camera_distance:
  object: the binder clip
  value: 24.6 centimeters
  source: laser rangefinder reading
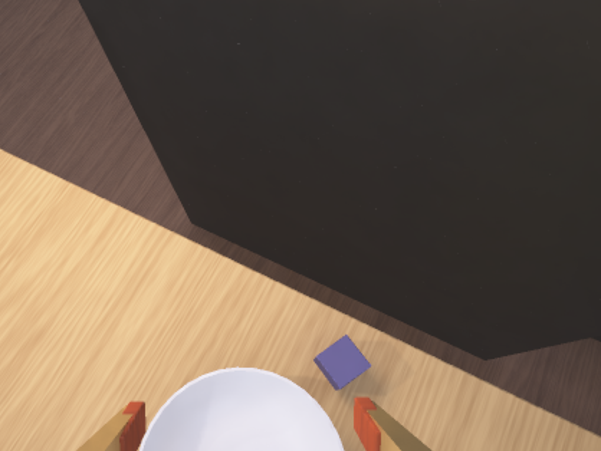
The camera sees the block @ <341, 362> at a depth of 35.7 centimeters.
